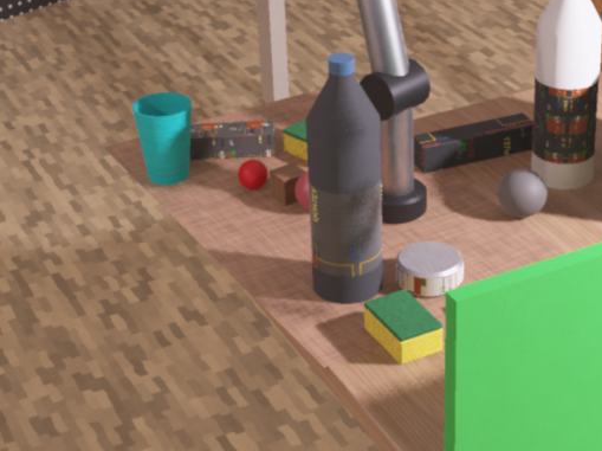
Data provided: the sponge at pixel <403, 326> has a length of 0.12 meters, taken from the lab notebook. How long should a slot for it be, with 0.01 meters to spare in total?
0.13 meters
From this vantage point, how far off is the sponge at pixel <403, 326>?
2.12 meters
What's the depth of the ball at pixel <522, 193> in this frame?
2.44 meters
